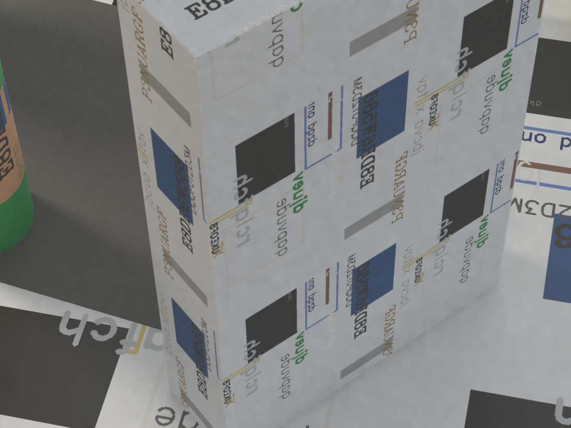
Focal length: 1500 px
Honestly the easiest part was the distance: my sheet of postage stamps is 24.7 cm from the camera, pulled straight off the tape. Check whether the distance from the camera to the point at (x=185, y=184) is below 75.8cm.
Yes.
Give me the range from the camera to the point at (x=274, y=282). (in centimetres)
69.7
